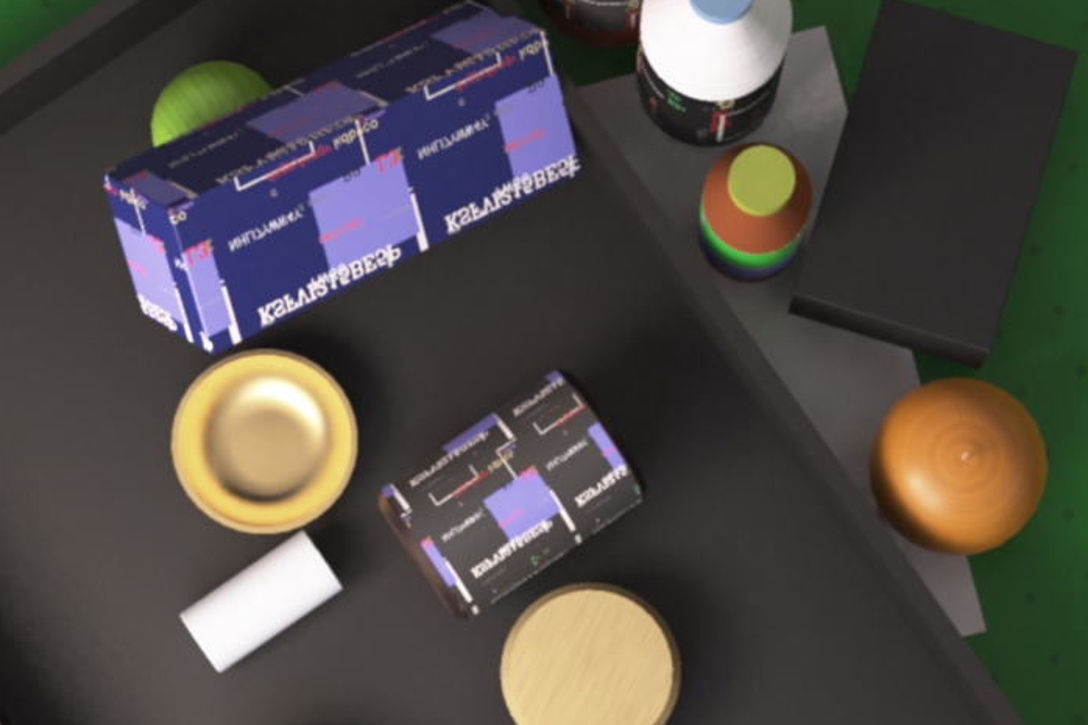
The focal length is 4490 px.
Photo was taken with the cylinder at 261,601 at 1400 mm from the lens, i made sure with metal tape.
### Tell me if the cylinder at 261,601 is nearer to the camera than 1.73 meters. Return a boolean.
true

